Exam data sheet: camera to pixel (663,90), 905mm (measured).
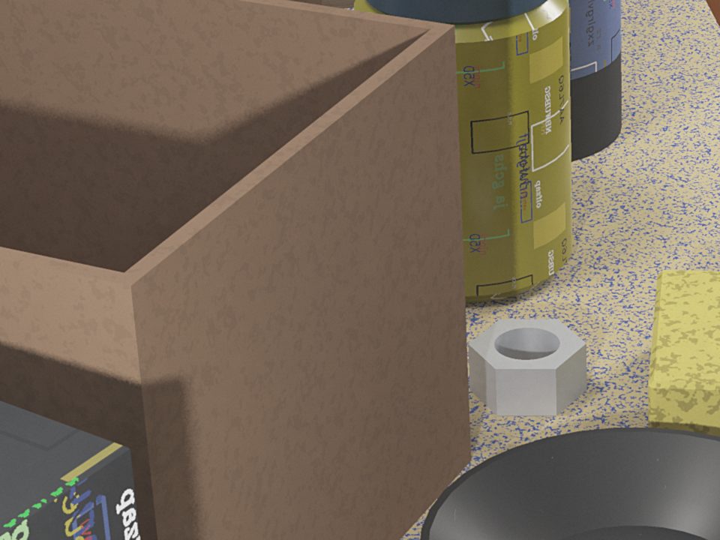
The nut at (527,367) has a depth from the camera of 705mm.
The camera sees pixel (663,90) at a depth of 905mm.
